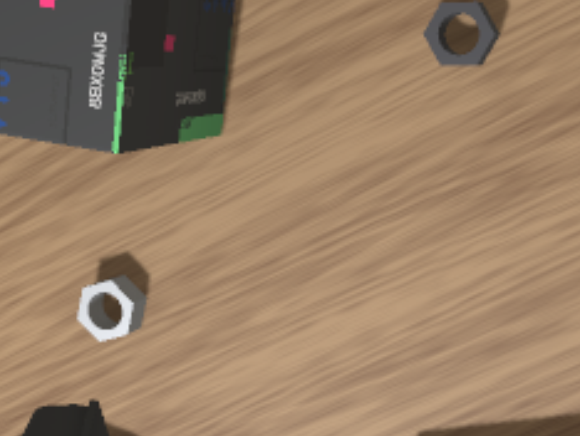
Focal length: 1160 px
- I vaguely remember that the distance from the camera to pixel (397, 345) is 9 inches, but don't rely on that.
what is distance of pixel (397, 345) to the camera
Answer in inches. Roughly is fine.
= 10
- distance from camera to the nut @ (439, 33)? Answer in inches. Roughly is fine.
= 9
